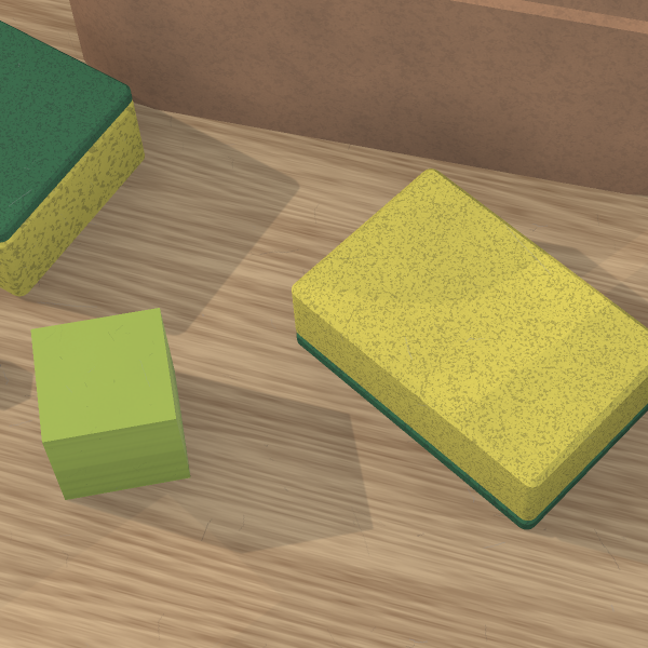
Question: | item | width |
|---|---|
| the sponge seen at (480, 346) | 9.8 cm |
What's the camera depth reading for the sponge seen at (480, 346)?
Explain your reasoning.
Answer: Actual span = 9.8 cm (given)
Endpoints: (403, 429), (548, 254)
Span in pixels = sqrt((548 - 403)^2 + (429 - 254)^2) = 227 px
Focal length: about 1690 px
Depth = focal length * actual span / span in pixels = 1690 * 9.8 / 227 = 73.0 cm
